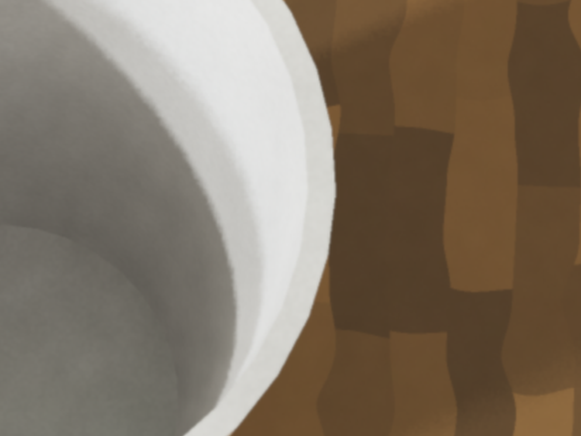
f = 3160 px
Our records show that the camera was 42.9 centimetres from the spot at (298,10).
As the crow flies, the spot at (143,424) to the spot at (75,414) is 0.9 centimetres.
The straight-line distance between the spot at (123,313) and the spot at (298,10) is 5 centimetres.
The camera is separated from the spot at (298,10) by 42.9 centimetres.
